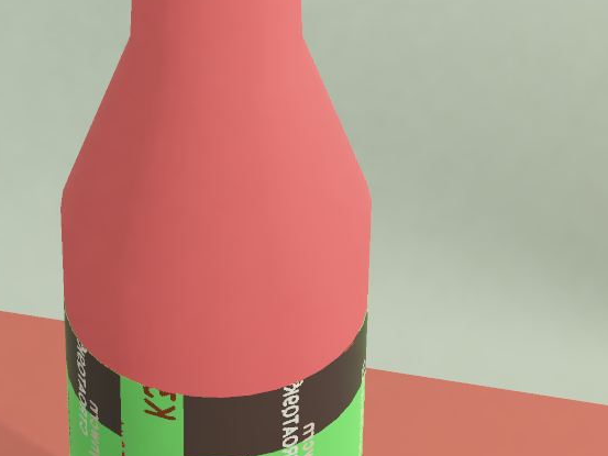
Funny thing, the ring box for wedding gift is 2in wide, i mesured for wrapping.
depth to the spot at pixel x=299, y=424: 25in.
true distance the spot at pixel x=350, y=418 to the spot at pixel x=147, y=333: 2in.
